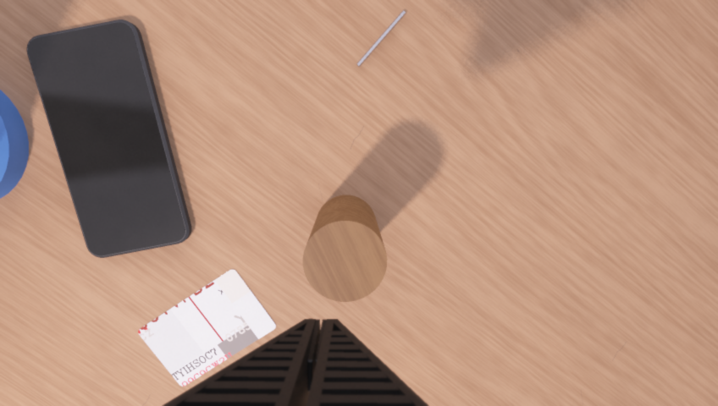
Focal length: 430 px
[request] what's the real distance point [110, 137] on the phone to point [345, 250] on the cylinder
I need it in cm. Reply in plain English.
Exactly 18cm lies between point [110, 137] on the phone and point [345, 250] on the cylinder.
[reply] The direct distance between point [110, 137] on the phone and point [345, 250] on the cylinder works out to 18cm.
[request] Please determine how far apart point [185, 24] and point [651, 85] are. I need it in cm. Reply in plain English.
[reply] Measured point to point, point [185, 24] and point [651, 85] are 31.1cm apart.
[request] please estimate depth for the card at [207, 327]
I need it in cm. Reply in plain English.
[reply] The card at [207, 327] is at a depth of 30.7cm.
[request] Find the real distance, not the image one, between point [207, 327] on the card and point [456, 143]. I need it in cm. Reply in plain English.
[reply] Straight-line distance, point [207, 327] on the card to point [456, 143]: 22cm.
